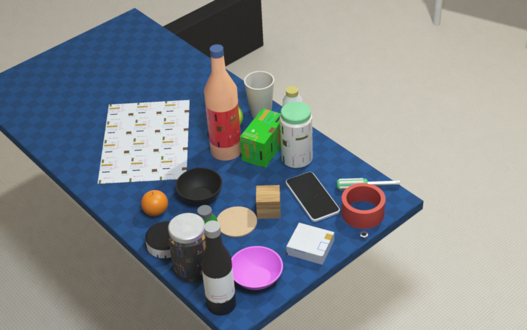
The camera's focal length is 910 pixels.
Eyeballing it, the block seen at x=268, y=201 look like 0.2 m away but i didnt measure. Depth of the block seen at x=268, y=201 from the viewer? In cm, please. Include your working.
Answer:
True size ≈ 5.3 cm
Edges: (256, 201), (280, 201)
Size in the image = 280 - 256 = 24 px
Distance = focal length · true size / size in the image = 910 · 5.3 / 24 = 201.0 cm
